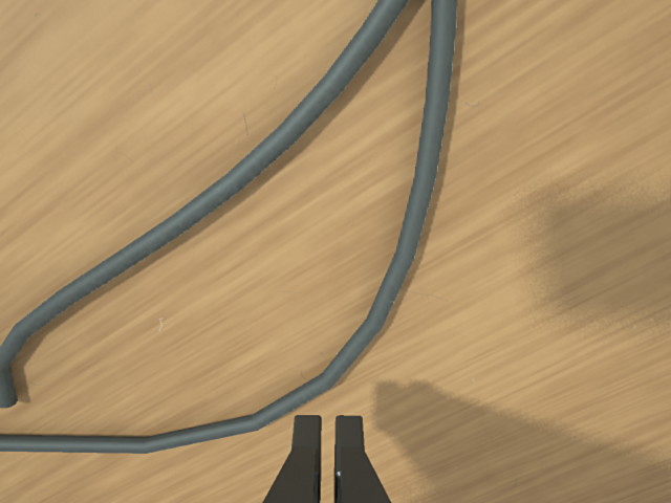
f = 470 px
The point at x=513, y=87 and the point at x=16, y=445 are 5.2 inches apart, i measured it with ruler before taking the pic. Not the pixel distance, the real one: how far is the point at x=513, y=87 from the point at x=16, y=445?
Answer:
Using the given value, 5.2 inches.
